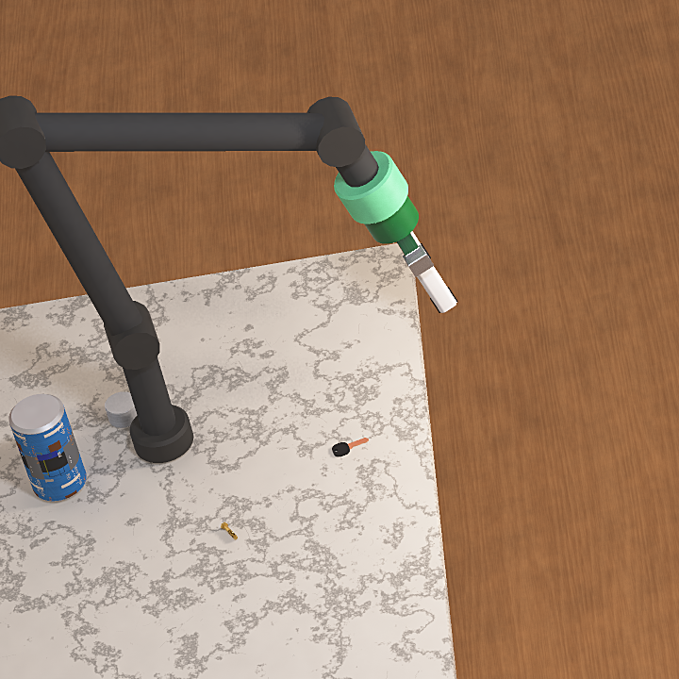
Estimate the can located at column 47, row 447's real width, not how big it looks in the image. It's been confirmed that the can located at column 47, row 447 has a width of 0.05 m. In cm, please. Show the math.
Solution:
Physical span ≈ 5.0 cm (given)
There's nothing to calculate: the width is 5.0 cm.
